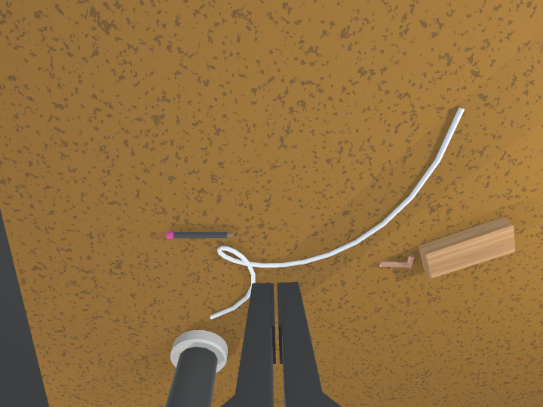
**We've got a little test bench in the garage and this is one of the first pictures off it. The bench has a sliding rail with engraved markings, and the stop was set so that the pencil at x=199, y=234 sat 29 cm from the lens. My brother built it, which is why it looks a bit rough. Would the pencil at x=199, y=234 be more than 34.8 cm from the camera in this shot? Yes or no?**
no

